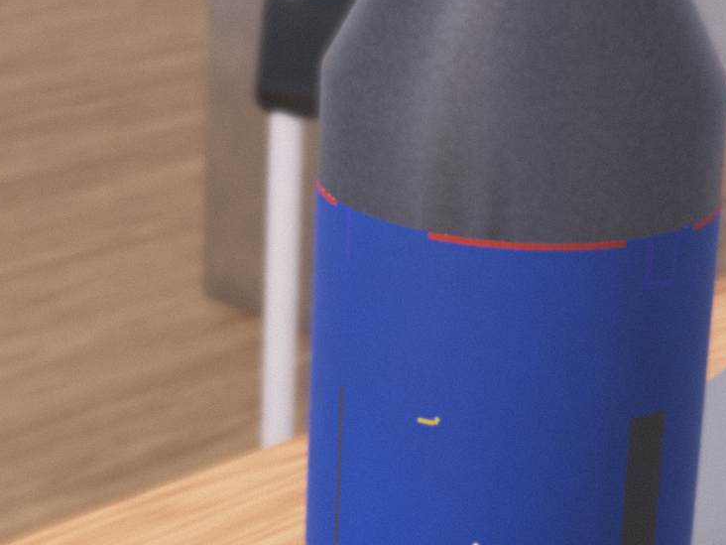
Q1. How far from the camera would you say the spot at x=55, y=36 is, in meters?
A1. It's roughly 4.33 m from the lens.

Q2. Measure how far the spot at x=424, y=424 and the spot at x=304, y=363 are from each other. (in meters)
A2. I'd say 2.52 m.

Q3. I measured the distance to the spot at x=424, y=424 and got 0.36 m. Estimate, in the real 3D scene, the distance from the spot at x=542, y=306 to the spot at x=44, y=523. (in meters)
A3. Straight line: 2.13 m.

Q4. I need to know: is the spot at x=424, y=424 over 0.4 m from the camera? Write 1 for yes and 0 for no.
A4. 0

